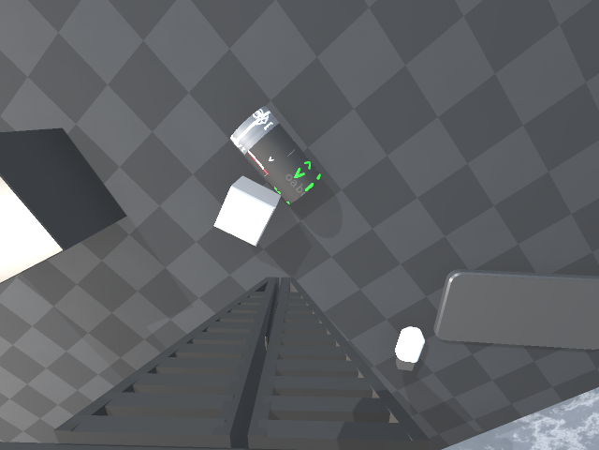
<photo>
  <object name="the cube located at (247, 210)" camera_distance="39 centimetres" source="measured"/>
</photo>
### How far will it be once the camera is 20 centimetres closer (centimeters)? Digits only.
19

